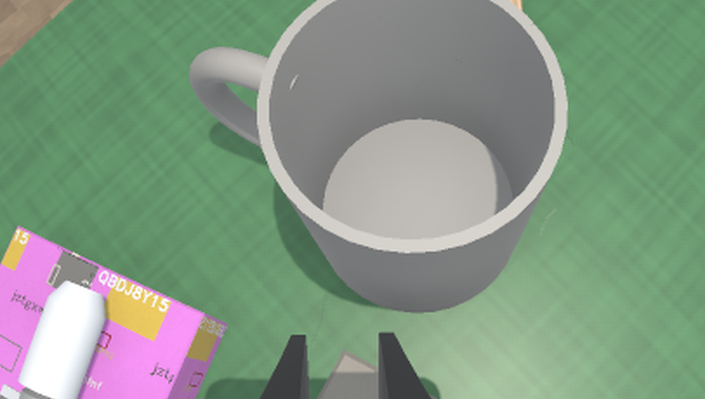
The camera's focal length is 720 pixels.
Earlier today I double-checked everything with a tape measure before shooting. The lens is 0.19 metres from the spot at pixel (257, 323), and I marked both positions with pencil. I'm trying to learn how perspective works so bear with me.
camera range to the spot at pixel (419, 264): 0.13 metres
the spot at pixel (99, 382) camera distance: 0.17 metres
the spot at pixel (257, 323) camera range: 0.19 metres
